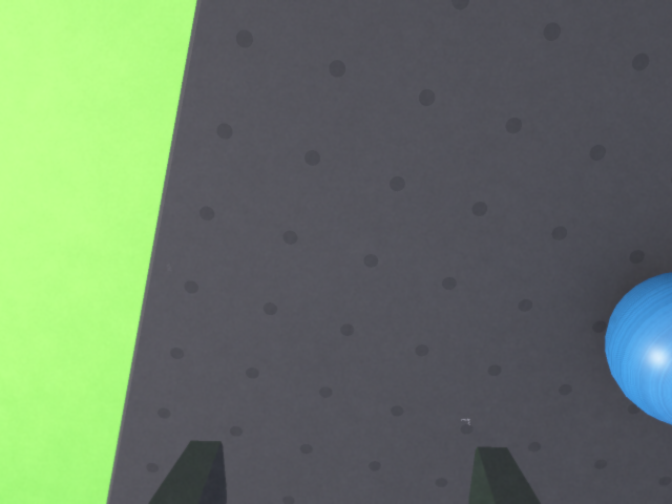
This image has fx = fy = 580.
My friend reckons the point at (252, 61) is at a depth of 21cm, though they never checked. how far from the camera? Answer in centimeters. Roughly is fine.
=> 20
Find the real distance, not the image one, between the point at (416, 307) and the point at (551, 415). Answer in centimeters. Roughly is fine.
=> 8
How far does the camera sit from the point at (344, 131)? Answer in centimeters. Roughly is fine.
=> 20
